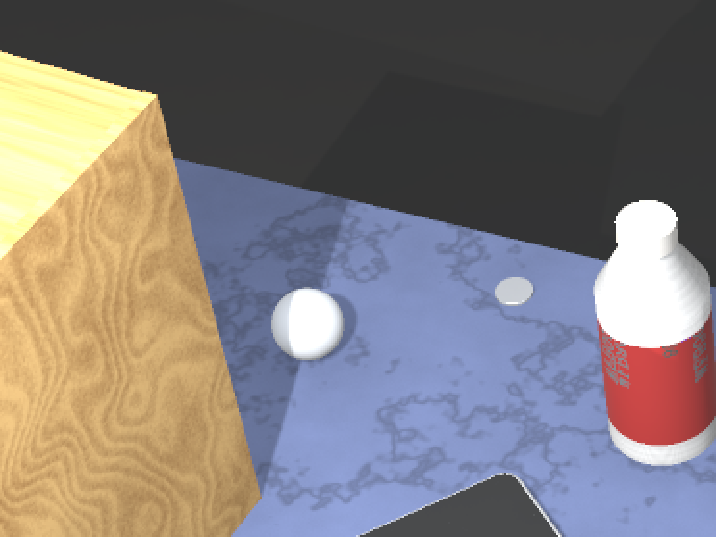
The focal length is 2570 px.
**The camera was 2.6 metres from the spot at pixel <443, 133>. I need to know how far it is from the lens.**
2.6 metres

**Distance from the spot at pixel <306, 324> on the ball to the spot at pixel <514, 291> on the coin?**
approximately 0.12 metres

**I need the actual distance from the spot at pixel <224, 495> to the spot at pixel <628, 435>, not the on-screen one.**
approximately 0.21 metres

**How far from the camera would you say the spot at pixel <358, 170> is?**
approximately 2.58 metres

